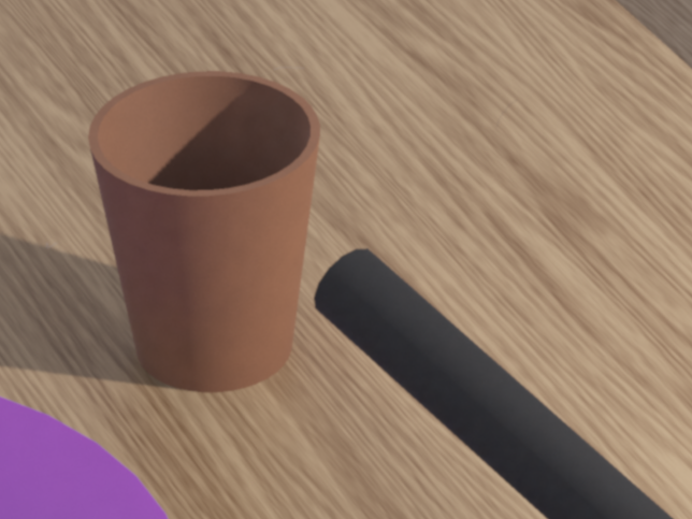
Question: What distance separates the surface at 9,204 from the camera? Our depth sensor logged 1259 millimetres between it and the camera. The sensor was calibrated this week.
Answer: 1259 millimetres.

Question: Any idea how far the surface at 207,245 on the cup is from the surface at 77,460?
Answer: 77 millimetres.

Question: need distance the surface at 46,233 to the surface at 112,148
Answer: 95 millimetres.

